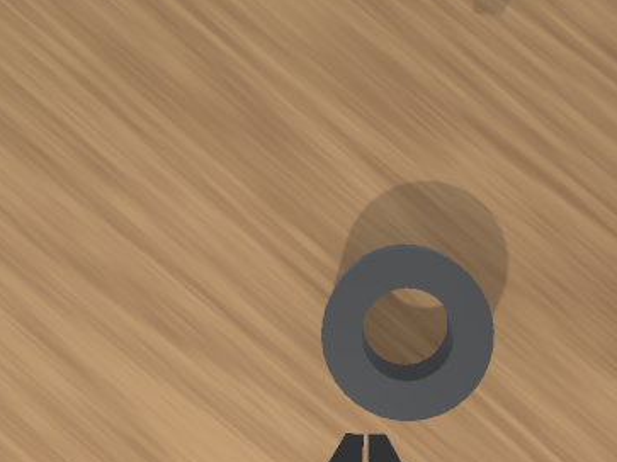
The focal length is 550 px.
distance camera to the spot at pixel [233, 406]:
21.8 cm
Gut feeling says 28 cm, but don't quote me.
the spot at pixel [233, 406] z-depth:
21.8 cm
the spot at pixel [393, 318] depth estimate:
20.9 cm
